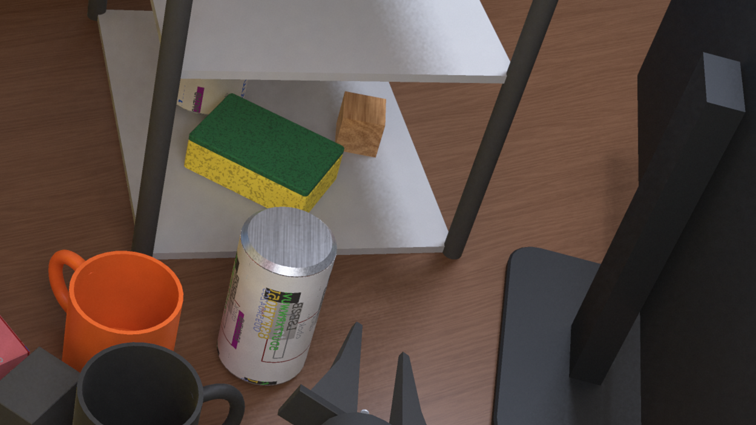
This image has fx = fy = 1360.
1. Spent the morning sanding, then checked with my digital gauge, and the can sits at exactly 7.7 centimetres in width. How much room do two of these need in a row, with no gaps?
15.4 centimetres
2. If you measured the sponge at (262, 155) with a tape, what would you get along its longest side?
14.2 centimetres
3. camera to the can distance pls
109.7 centimetres
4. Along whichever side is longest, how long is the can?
16 centimetres
